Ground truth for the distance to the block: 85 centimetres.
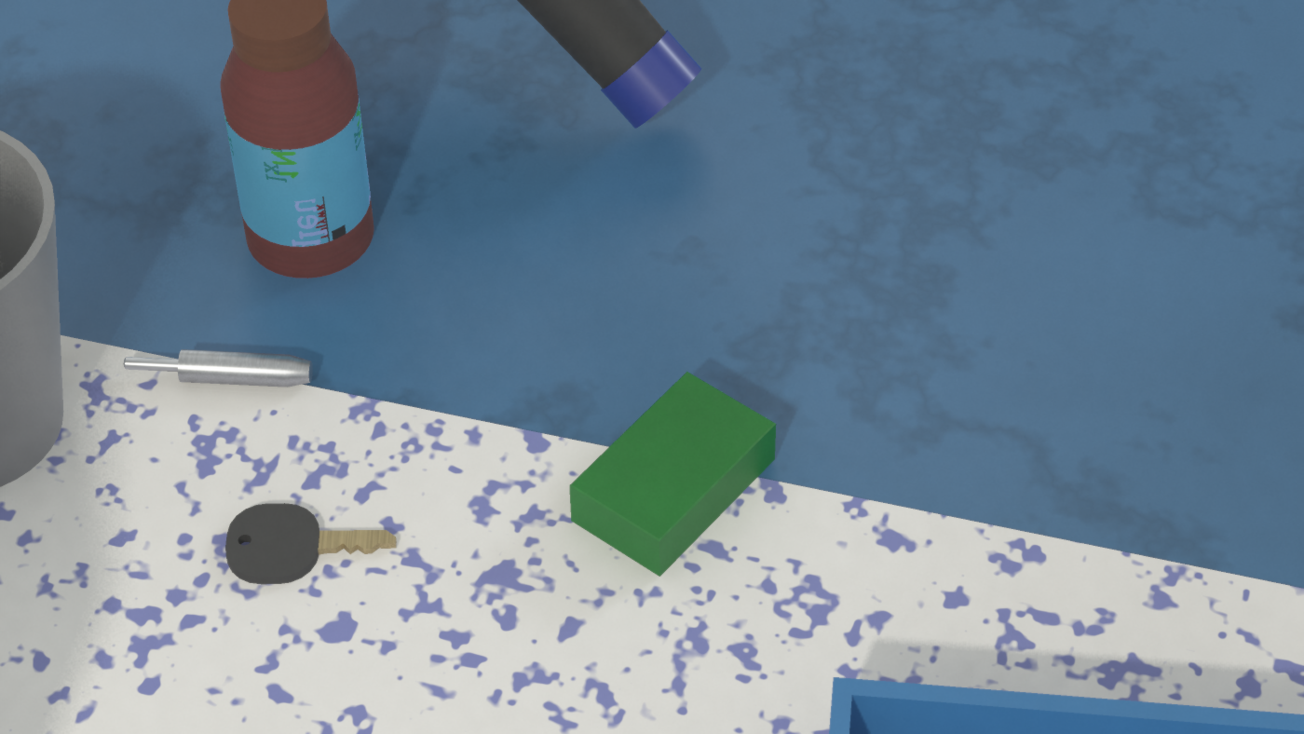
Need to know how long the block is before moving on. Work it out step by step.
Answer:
Distance from the camera = 85.0 cm (as stated)
Edges: (603, 541), (742, 403)
Apparent span = sqrt((742 - 603)^2 + (541 - 403)^2) = 196 px
Focal length: about 2850 px
True span = distance from the camera * apparent span / focal length = 85.0 * 196 / 2850 = 5.8 cm
